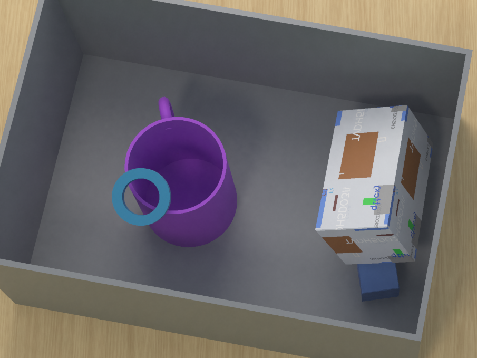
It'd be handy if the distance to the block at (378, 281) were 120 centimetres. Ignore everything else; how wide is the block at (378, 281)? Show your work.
Depth ≈ 138.3 cm
Opposite edges: (359, 282), (397, 277)
Size in the image = √((397 − 359)² + (282 − 277)²) = 38 px
Focal length ≈ 1510 px
Real size = depth × size in the image ÷ focal length = 138.3 × 38 ÷ 1510 = 3.5 cm
